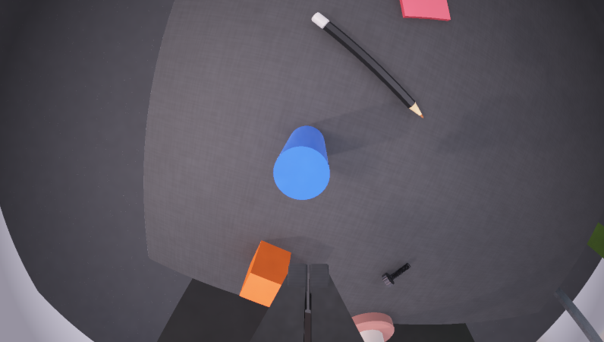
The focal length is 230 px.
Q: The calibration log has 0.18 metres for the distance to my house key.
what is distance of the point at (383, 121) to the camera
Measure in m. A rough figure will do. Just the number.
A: 0.21
